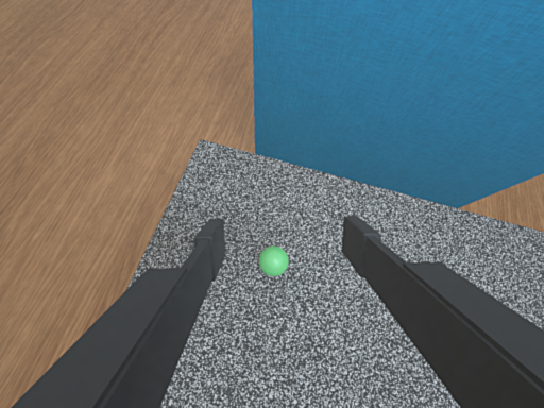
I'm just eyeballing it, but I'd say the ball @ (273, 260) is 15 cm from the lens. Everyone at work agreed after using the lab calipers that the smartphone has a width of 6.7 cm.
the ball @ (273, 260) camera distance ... 28 cm
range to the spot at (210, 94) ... 132 cm
